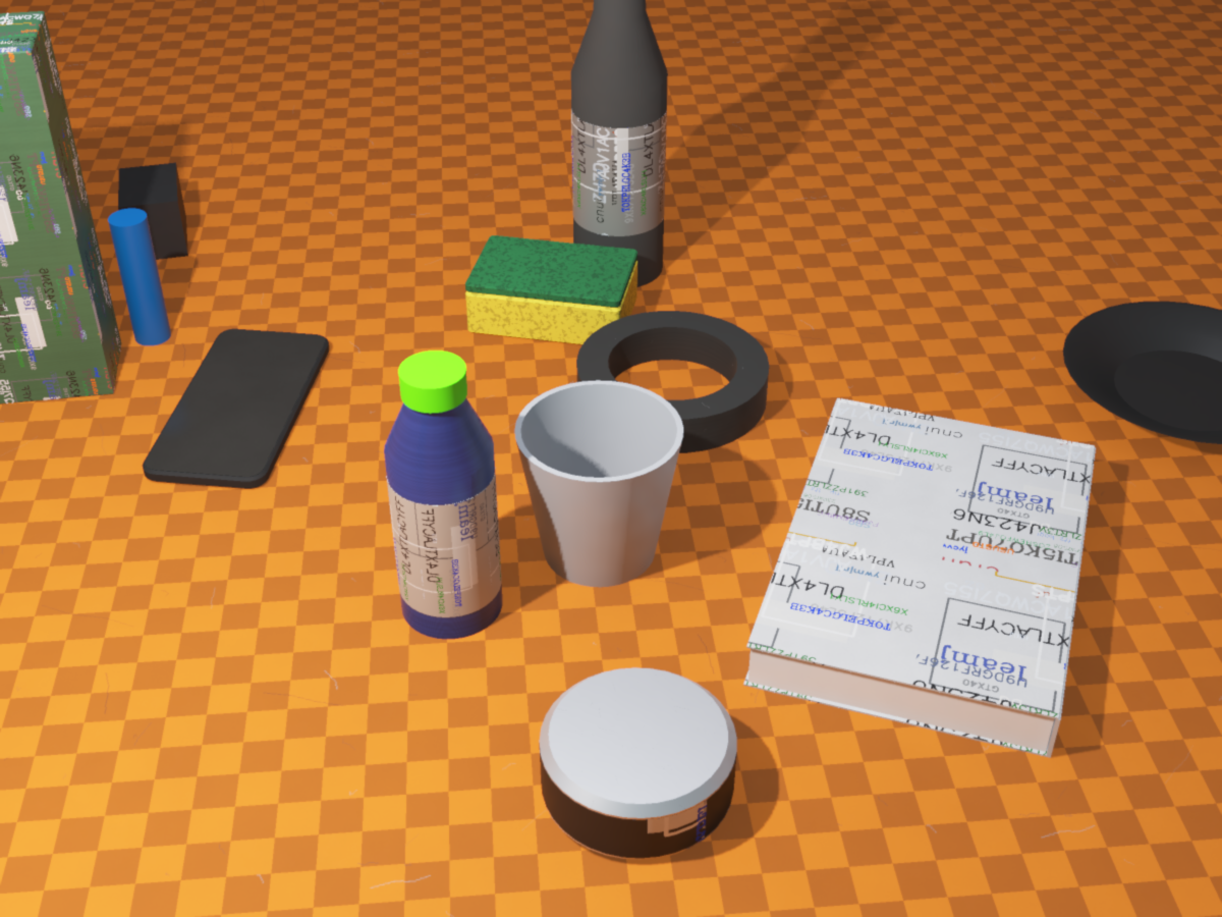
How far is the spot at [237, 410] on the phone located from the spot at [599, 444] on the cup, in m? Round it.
0.23 meters

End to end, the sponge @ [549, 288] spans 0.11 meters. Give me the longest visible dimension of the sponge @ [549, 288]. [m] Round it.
0.11 meters

